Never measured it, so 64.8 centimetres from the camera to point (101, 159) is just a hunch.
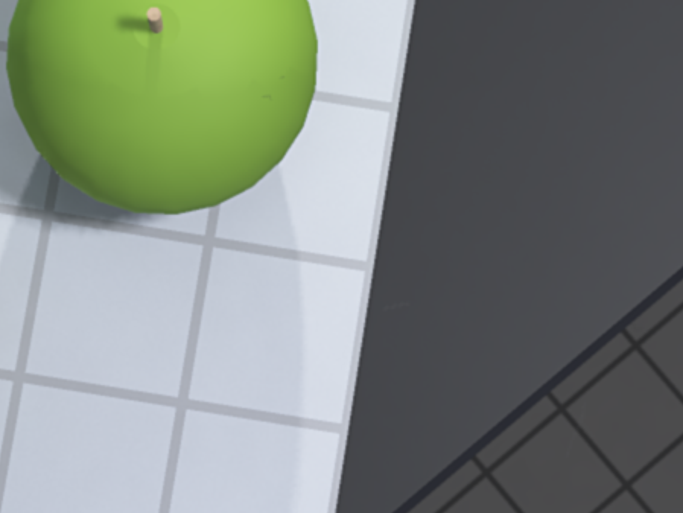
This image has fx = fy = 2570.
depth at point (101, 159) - 47.6 centimetres
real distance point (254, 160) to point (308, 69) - 2 centimetres
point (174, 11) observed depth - 46.9 centimetres
